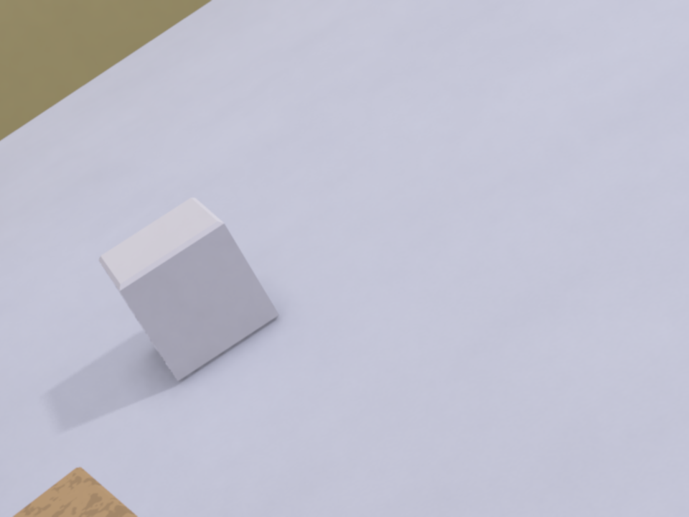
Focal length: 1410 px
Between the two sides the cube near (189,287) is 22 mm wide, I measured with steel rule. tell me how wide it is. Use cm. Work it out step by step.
Real size: about 2.2 cm (given)
Answer: 2.2 cm
